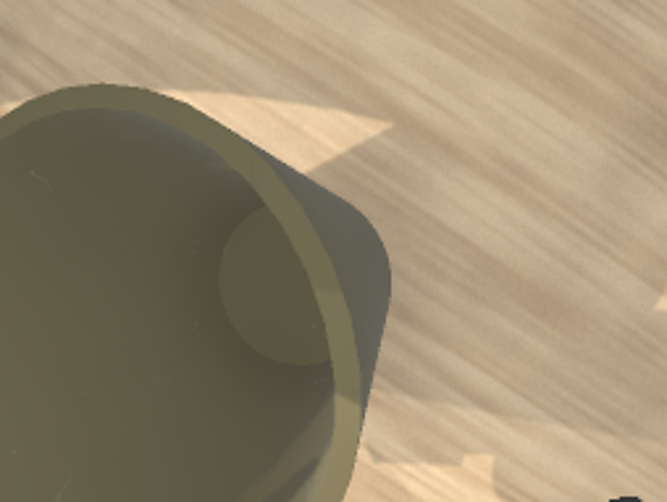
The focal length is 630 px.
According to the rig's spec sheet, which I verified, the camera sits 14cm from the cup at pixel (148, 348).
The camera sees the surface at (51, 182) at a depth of 9.7cm.
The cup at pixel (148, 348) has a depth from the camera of 14cm.
